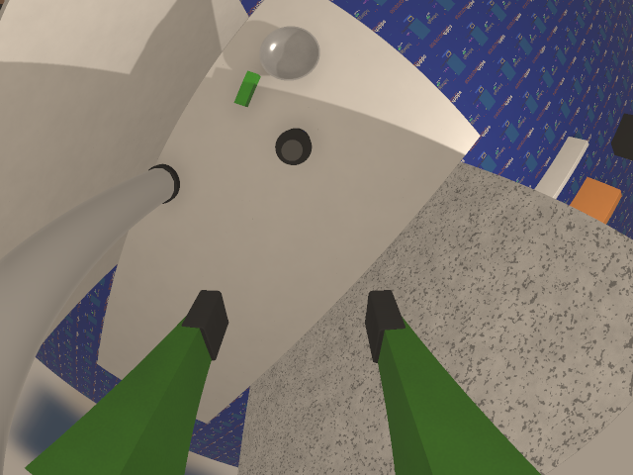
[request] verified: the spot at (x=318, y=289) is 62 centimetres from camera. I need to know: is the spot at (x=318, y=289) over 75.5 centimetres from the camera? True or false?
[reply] False
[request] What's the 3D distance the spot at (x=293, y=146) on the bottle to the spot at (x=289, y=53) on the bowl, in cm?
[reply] 23 centimetres
